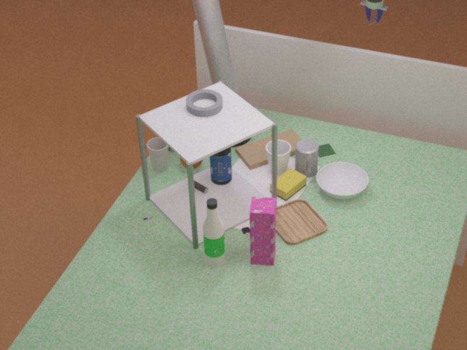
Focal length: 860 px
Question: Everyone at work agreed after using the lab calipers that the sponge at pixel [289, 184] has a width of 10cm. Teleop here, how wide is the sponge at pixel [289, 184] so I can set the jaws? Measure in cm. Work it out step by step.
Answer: True span ≈ 10.0 cm (as stated)
There's nothing to calculate: the width is 10.0 cm.
